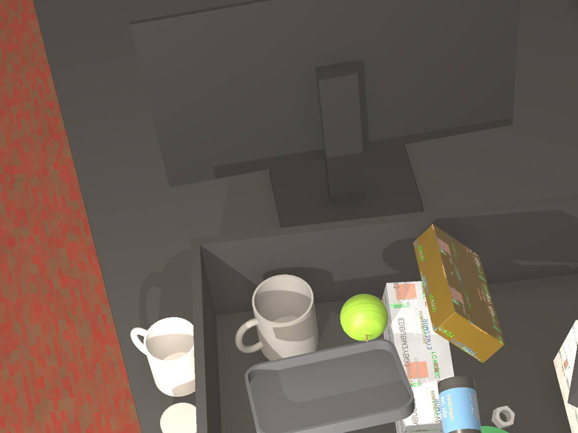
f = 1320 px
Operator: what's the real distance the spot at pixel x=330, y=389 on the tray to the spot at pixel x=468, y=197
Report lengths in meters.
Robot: 0.49
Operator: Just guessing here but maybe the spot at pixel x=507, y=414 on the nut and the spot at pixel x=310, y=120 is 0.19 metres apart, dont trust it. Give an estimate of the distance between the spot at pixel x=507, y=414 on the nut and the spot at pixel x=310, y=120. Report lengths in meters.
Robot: 0.51
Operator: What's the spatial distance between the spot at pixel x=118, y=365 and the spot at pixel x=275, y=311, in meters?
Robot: 1
